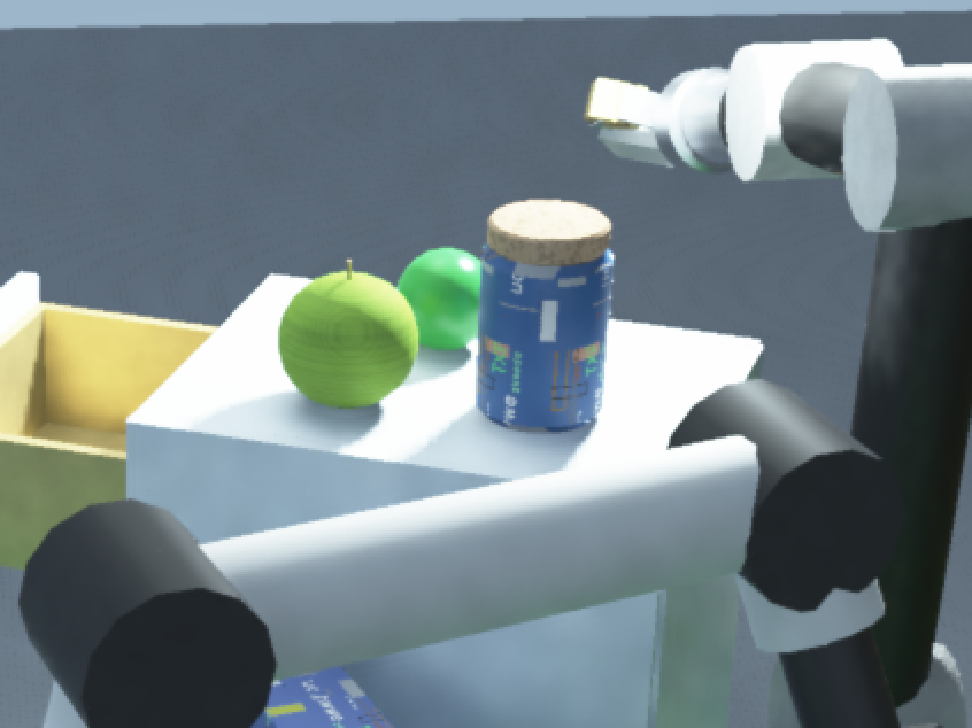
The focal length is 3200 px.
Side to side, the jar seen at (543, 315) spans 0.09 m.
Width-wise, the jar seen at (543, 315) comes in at 0.09 m.
